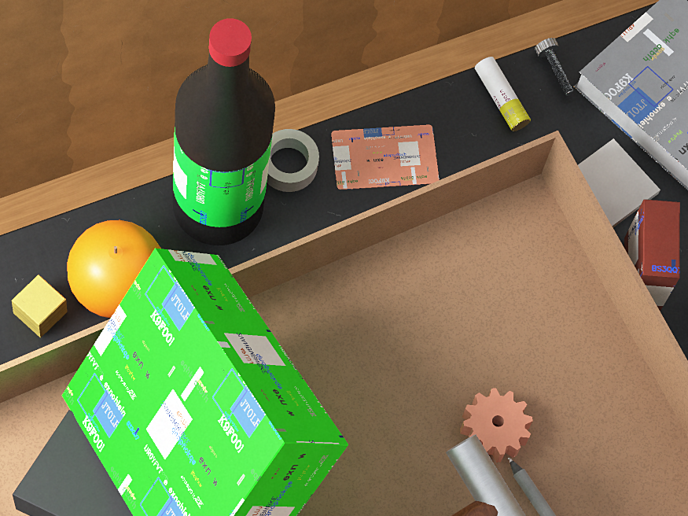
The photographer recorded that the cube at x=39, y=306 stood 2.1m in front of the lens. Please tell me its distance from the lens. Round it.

2.1m.

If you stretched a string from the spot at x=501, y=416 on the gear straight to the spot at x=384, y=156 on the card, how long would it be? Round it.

~0.3m.

